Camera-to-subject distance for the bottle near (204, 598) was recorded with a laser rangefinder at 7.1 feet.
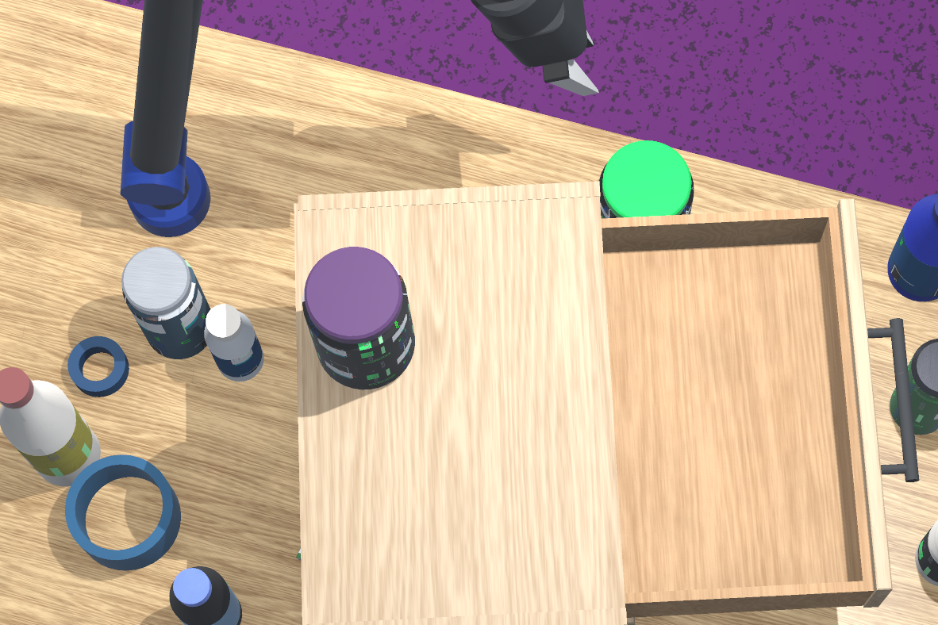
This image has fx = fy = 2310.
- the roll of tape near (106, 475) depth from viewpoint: 7.7 feet
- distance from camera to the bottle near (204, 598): 7.1 feet
